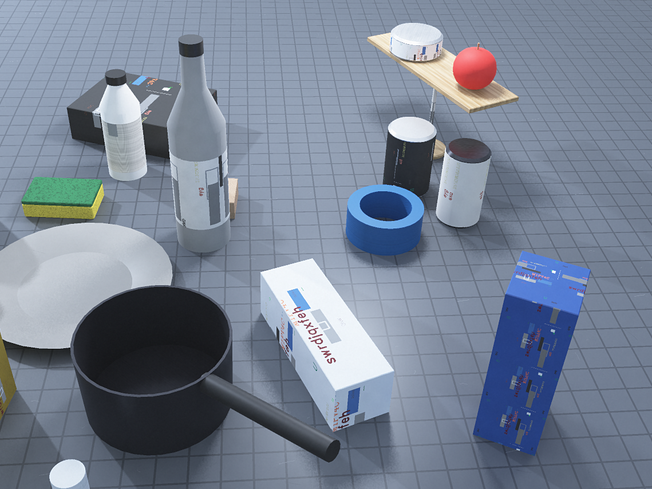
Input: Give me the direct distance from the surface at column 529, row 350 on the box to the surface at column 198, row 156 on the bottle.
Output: 491 mm
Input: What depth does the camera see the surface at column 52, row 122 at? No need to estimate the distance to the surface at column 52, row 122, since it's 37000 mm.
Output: That 37000 mm doesn't fit this picture. I'd estimate 1400 mm.
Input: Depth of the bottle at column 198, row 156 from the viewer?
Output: 1031 mm
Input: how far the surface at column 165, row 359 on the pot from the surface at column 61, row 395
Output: 123 mm
